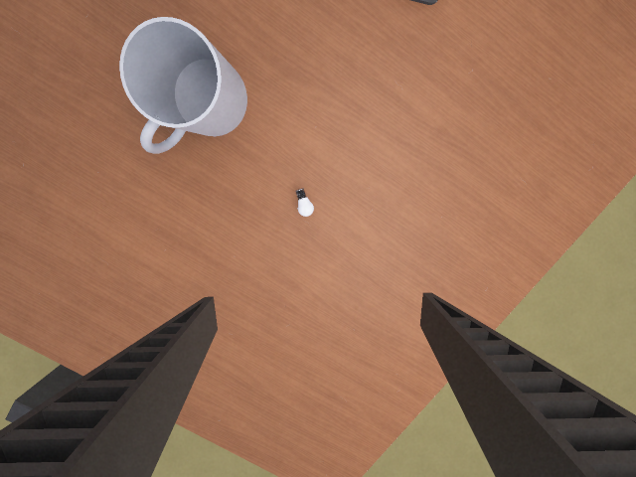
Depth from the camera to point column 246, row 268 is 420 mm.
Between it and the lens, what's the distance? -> 420 mm
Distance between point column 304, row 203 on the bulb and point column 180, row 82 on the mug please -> around 200 mm
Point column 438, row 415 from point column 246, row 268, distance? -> around 1580 mm
